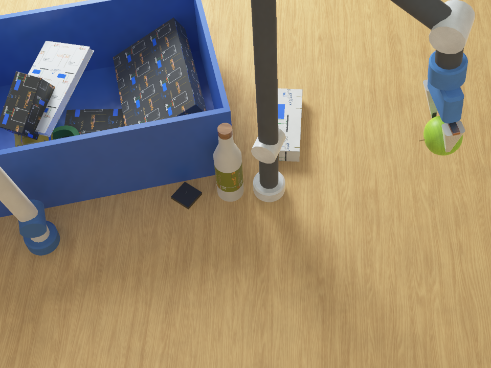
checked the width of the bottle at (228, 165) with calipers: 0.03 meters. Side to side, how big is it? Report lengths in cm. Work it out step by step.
True size ≈ 3.0 cm (from the question)
There's nothing to calculate: the width is 3.0 cm.
